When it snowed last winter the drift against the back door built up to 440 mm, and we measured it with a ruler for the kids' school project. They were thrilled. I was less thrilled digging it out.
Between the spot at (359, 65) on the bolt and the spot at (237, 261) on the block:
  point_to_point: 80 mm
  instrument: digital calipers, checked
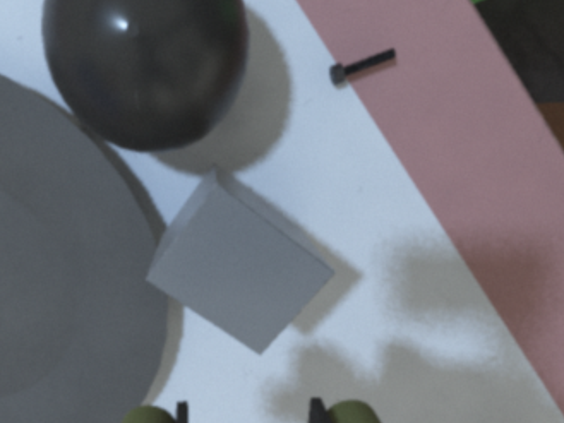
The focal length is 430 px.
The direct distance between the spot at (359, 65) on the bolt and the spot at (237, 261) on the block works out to 80 mm.
